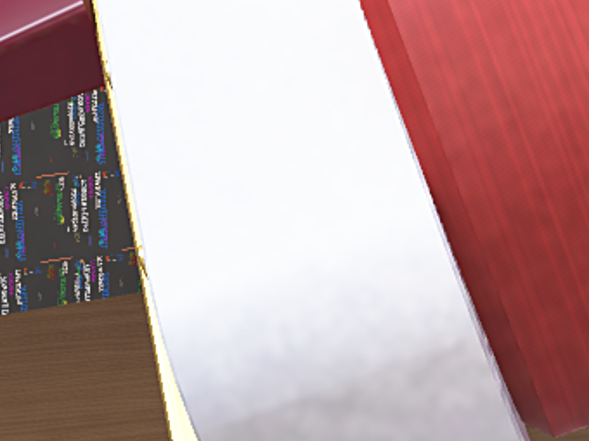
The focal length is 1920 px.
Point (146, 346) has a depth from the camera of 340 cm.
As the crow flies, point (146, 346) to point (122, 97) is 319 cm.
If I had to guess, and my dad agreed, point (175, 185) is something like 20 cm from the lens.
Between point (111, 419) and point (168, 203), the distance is 290 cm.
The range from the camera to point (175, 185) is 22 cm.
